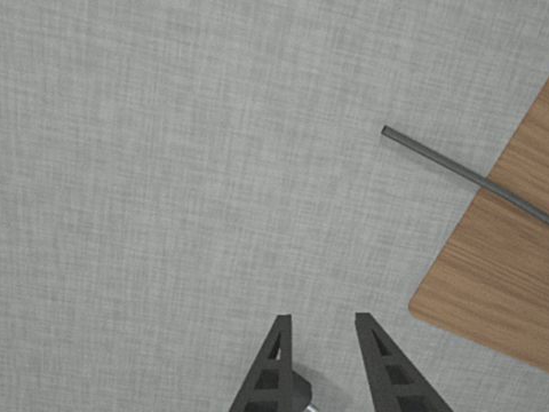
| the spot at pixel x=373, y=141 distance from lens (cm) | 20.5 |
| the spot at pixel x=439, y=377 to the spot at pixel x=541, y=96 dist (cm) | 19.4 |
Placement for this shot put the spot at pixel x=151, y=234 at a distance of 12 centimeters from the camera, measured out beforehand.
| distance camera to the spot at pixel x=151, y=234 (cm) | 12 |
